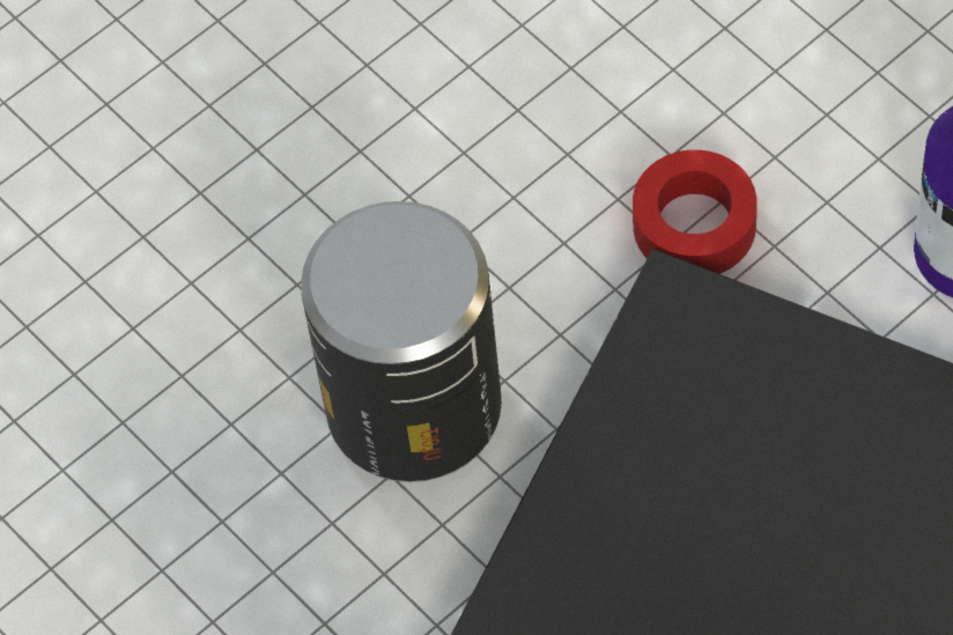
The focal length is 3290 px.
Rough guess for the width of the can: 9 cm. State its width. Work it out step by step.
Depth ≈ 130.5 cm
Opposite edges: (312, 351), (494, 332)
Size in the image = √((494 - 312)² + (351 - 332)²) = 183 px
Physical size = depth · size in the image / focal length = 130.5 · 183 / 3290 = 7.3 cm
